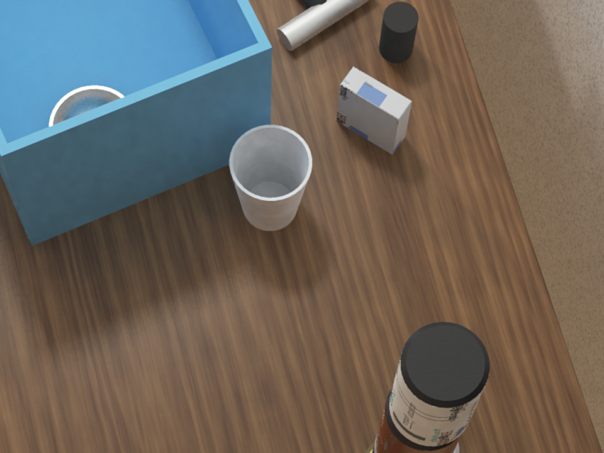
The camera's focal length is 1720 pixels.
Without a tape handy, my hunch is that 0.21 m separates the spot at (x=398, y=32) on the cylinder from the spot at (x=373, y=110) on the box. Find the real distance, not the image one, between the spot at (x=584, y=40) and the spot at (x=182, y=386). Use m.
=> 0.6 m
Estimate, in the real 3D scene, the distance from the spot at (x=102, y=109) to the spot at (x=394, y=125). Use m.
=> 0.32 m
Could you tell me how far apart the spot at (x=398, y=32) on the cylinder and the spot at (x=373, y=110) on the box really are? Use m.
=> 0.09 m
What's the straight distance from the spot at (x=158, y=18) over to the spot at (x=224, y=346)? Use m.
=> 0.36 m
